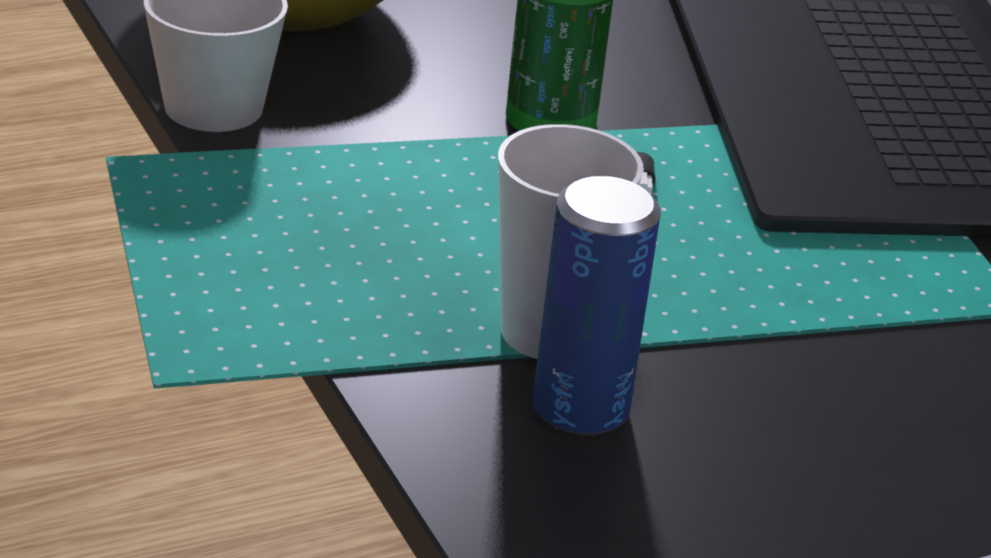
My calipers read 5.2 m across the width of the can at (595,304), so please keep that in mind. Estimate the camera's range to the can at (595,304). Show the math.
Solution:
5.2 m can't be right, so I'll go by the picture.
Real span ~ 5.2 cm
Edges: (545, 298), (645, 313)
Span in the image = sqrt((645 - 545)**2 + (313 - 298)**2) = 101 px
Focal length ~ 2100 px
Depth = focal length * real span / span in the image = 2100 * 5.2 / 101 = 108.1 cm
